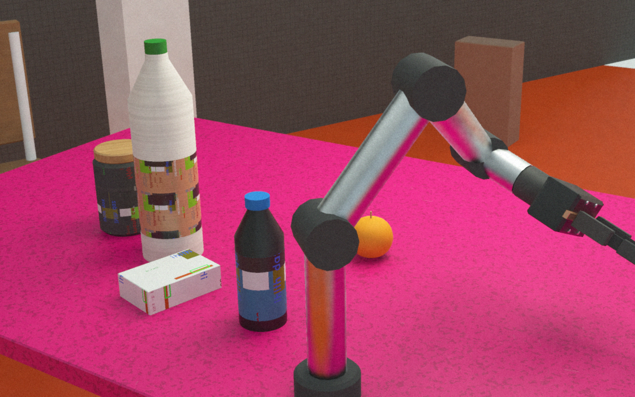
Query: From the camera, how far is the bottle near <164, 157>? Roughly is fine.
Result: Depth: 49 in.
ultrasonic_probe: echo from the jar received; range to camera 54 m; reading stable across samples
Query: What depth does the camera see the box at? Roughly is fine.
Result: It's about 47 in away.
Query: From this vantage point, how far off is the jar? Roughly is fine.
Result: That 54 m doesn't fit this picture. I'd estimate 54 in.
